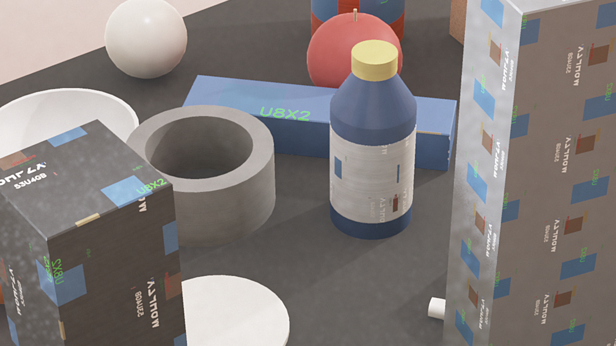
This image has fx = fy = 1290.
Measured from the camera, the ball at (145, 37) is 101.9 cm away.
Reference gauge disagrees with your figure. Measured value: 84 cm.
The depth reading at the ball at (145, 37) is 84 cm.
